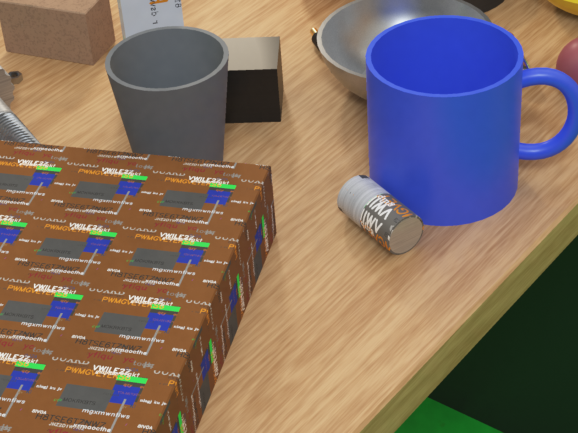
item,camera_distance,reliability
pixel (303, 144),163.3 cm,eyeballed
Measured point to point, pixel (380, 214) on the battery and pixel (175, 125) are 13.2 cm apart.
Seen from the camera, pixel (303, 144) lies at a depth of 91.9 cm.
